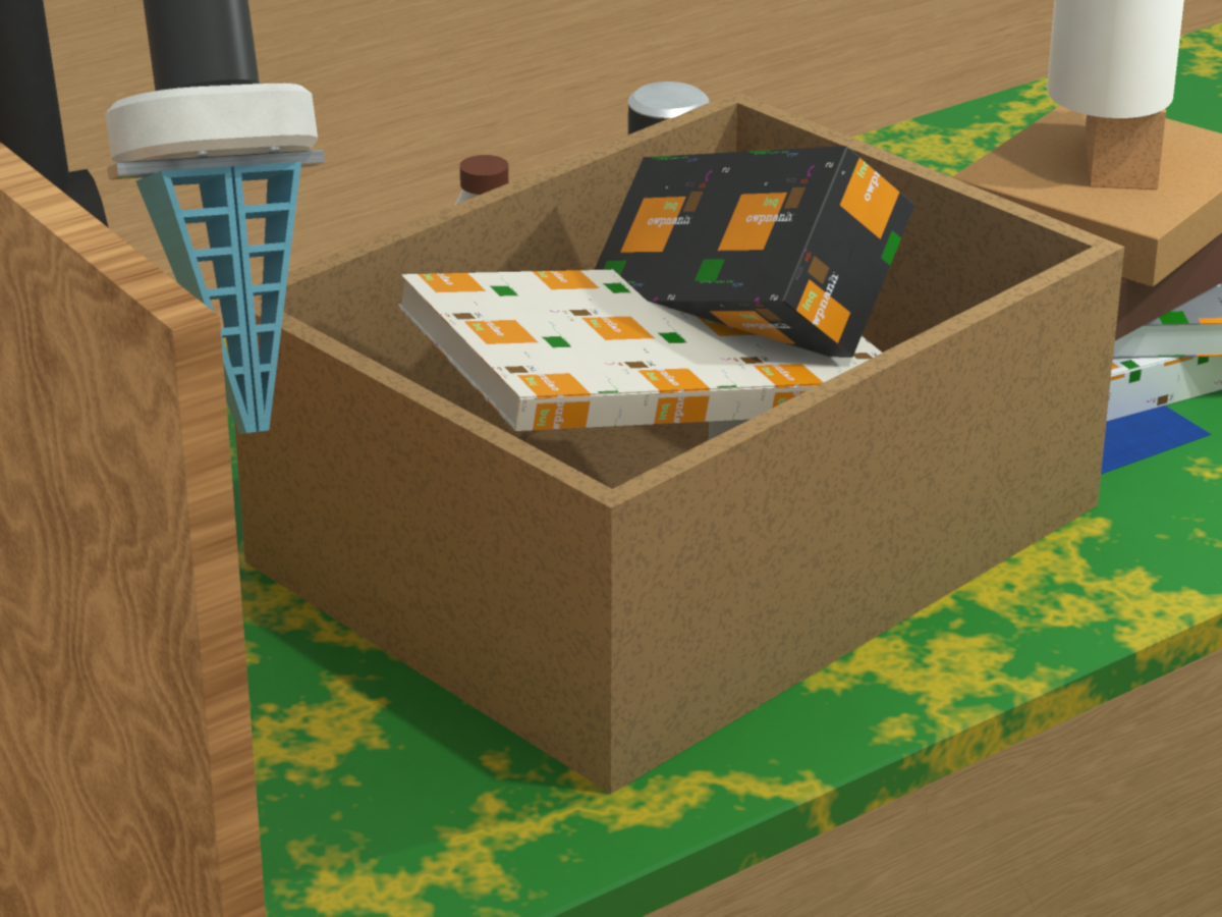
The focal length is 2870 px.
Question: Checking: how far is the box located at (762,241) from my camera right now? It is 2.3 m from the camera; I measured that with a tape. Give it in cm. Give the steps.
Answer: Distance from the camera = 230.0 cm (as stated)
So the depth is 230.0 cm.
